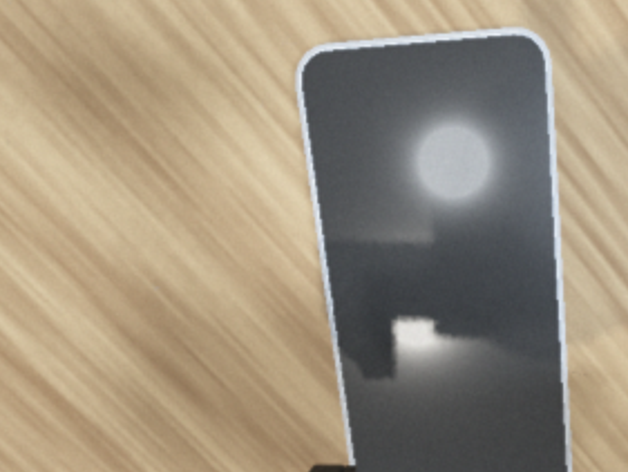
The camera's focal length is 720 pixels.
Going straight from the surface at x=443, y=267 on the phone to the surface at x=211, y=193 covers 78 mm.
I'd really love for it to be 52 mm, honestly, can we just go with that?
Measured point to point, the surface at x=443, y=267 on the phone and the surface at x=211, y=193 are 78 mm apart.
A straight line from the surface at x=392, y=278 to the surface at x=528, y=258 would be 44 mm long.
